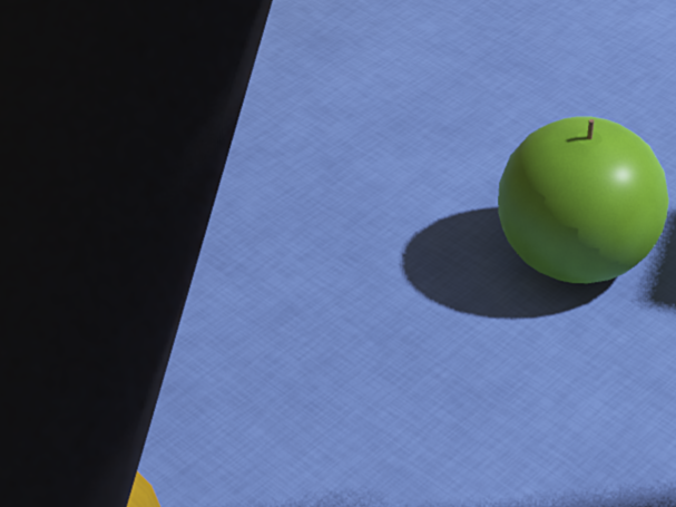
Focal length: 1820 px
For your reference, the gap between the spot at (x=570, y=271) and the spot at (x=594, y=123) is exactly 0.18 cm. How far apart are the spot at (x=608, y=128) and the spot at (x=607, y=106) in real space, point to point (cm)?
~13.6 cm
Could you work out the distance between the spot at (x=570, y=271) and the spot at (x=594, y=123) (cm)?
Roughly 7.1 cm. The 0.18 cm figure must have the wrong number or unit.
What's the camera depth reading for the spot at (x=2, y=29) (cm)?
~33.7 cm
